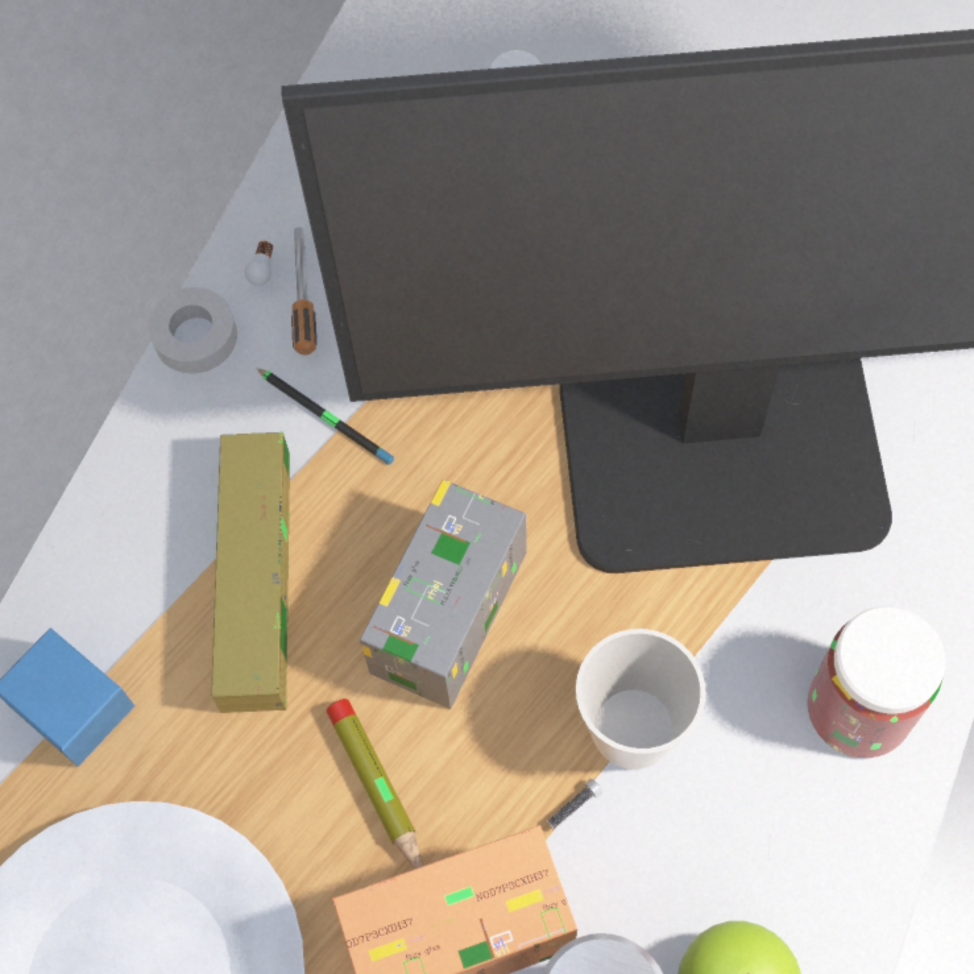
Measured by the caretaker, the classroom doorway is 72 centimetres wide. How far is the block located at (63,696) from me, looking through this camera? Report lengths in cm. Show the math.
Physical span ≈ 7.5 cm
Opposite edges: (20, 657), (107, 734)
Span in pixels = sqrt((107 - 20)^2 + (734 - 657)^2) = 116 px
Focal length ≈ 1660 px
Distance = focal length * physical span / span in pixels = 1660 * 7.5 / 116 = 107.3 cm
